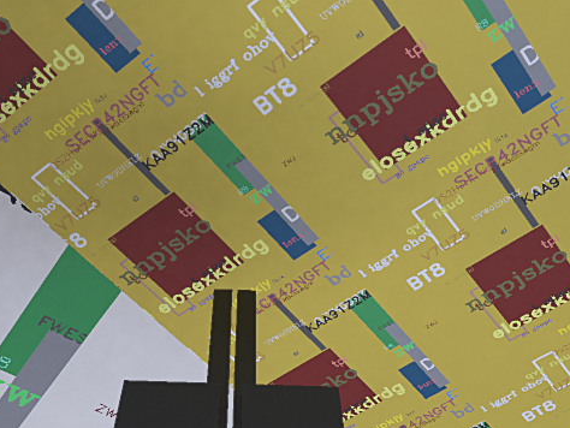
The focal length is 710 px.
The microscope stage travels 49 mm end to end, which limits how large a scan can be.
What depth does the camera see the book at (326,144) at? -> 177 mm
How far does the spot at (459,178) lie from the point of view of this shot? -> 184 mm
